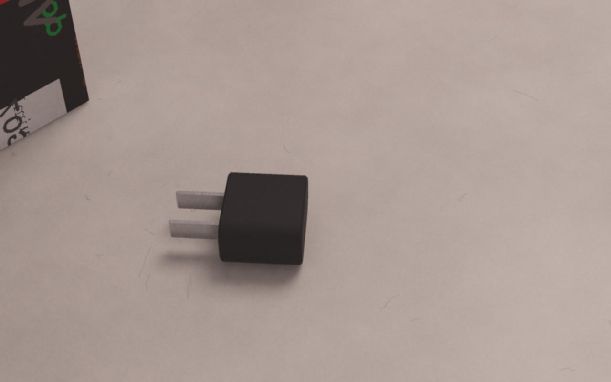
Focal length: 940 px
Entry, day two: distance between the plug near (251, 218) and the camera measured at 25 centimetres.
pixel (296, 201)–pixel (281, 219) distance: 0.8 centimetres.
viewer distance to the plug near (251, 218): 25 centimetres.
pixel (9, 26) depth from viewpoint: 27.2 centimetres.
